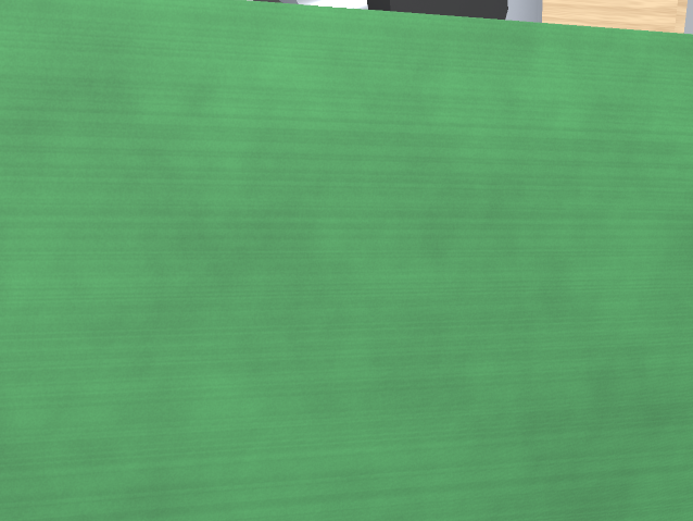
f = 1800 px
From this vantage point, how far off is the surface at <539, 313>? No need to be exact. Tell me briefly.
The surface at <539, 313> has a depth from the camera of 0.71 meters.
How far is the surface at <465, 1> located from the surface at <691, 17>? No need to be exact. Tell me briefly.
Measured in 3D, the distance from the surface at <465, 1> to the surface at <691, 17> is 3.9 meters.
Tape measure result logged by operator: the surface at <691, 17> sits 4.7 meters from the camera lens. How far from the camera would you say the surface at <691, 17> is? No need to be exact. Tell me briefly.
Along the camera's viewing axis, the surface at <691, 17> is 4.7 meters out.
